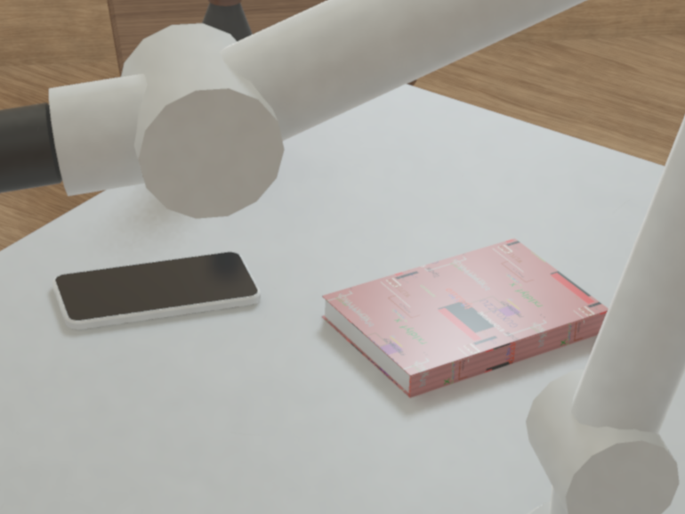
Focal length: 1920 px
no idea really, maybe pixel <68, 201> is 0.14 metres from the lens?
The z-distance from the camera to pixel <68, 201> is 3.42 metres.
